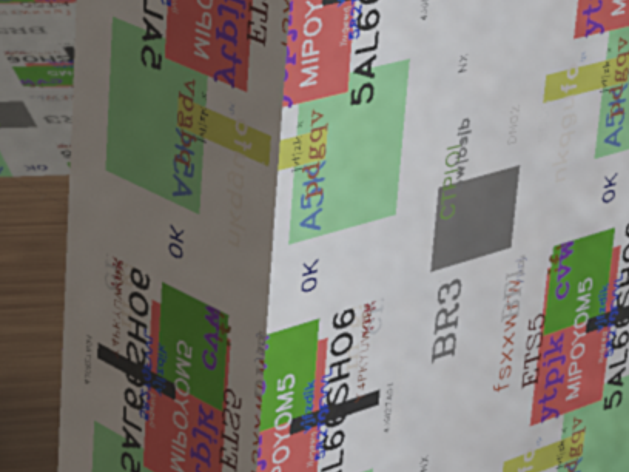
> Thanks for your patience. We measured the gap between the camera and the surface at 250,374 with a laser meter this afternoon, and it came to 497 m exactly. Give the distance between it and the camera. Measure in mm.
It looks closer to 497 millimetres, so I'd double-check that 497 m.
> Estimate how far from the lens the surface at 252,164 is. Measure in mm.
The depth is 484 millimetres.
